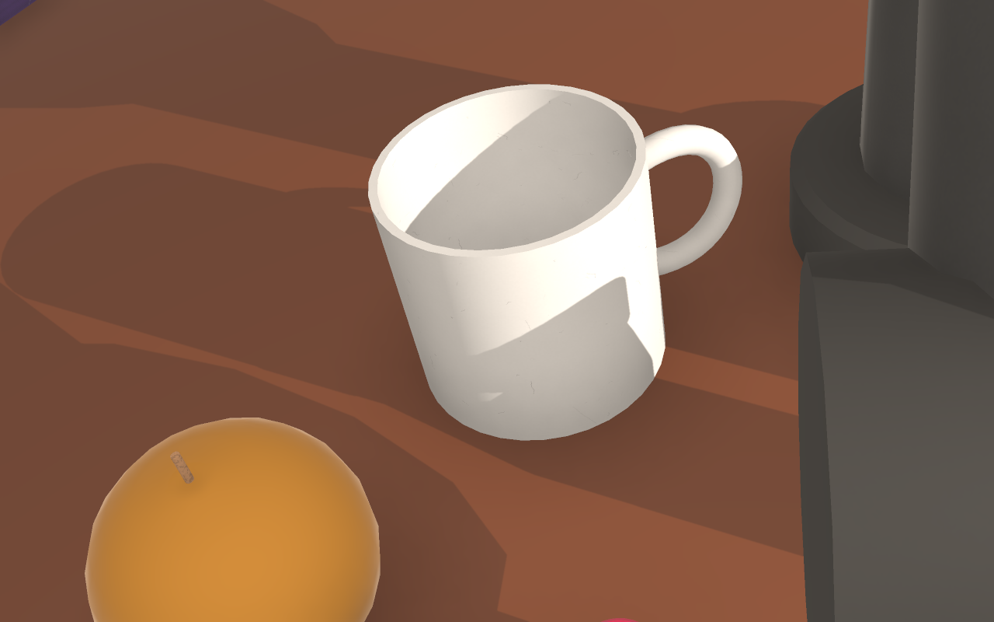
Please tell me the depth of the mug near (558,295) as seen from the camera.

Roughly 32.9 centimeters.

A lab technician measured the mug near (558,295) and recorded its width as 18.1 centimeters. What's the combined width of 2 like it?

Going by the figure you gave, it's 36.2 centimeters.

